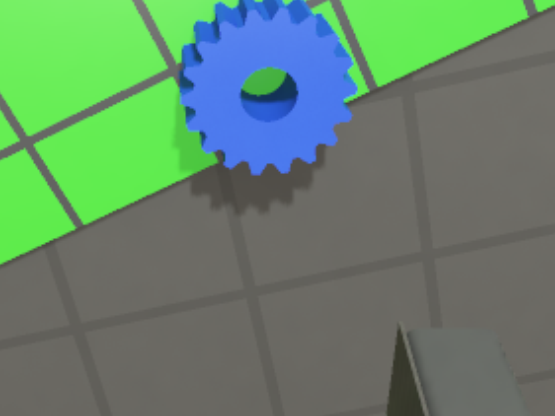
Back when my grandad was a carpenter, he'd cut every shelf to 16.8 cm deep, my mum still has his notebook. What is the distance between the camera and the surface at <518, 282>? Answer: Approx. 24.3 cm
